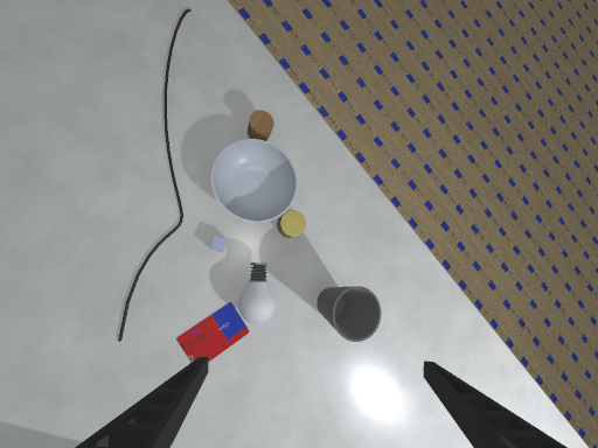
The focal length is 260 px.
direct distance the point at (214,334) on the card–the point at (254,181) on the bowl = 0.23 metres.
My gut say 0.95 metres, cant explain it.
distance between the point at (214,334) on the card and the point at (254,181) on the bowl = 0.23 metres.
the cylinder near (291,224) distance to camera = 0.4 metres.
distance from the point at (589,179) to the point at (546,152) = 0.45 metres.
